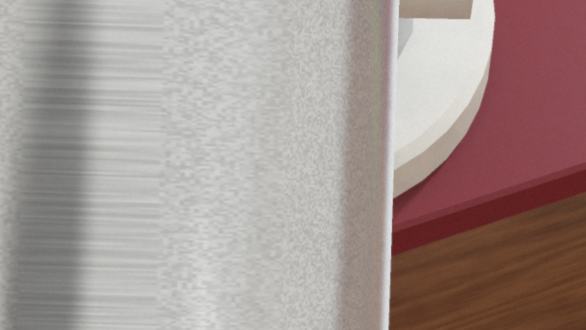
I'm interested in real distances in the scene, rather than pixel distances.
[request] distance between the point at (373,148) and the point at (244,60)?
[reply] approx. 2.8 centimeters
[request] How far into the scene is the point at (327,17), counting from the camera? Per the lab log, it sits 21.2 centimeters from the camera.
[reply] 21.2 centimeters
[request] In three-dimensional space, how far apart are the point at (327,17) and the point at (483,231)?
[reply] approx. 122.5 centimeters
